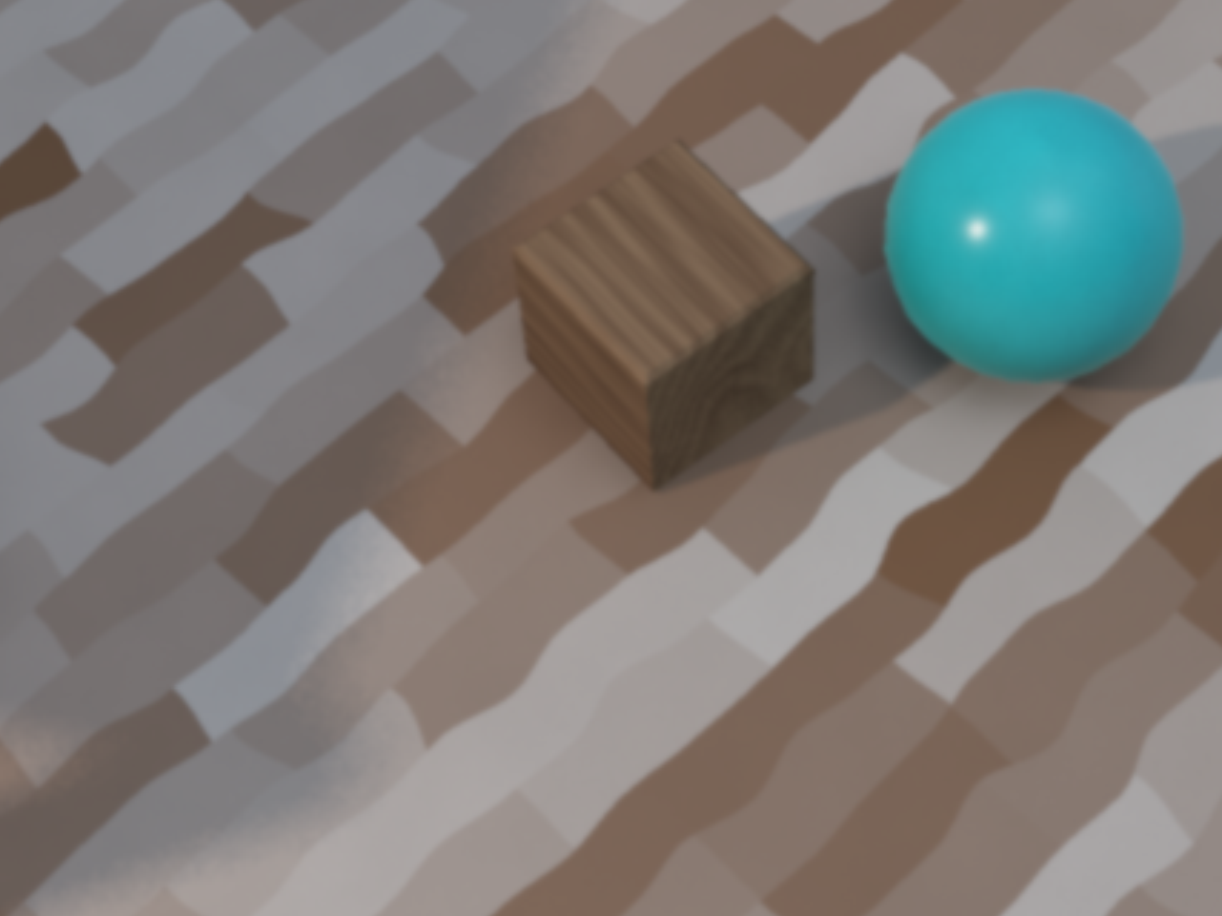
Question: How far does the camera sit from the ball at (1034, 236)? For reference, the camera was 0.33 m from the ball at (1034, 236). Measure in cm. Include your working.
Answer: Depth: about 33.0 cm (from the question)
No estimate is needed, so the answer is 33.0 cm.
